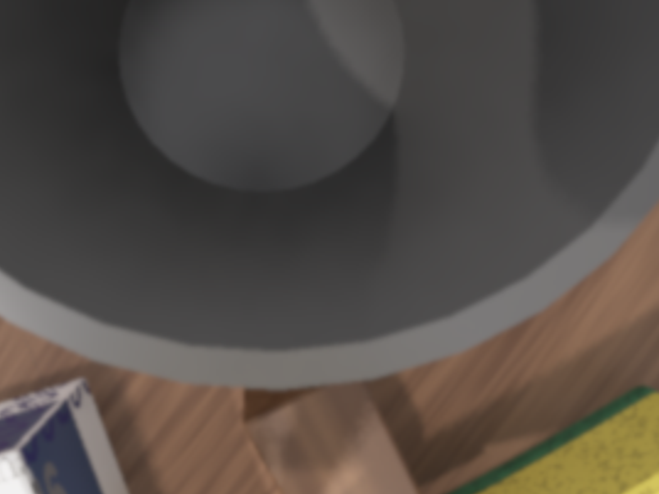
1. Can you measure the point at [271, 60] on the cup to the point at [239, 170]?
2.1 cm.
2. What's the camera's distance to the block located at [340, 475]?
12.6 cm.
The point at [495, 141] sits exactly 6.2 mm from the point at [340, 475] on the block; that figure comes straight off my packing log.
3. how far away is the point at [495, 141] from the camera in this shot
9.4 cm.
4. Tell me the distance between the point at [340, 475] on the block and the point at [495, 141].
I think there's been a mix-up: it looks like 6.2 cm, not 6.2 mm.
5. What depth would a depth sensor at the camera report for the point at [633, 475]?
12.6 cm.
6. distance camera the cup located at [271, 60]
14.4 cm.
